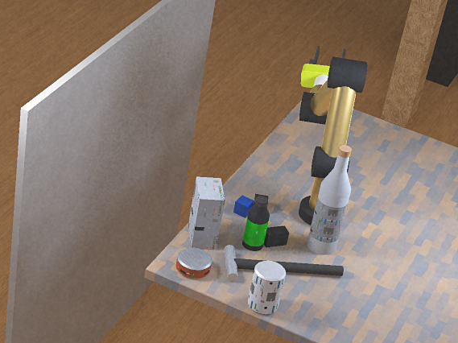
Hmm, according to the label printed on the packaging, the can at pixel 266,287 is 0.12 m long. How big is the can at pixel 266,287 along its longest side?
0.12 m.
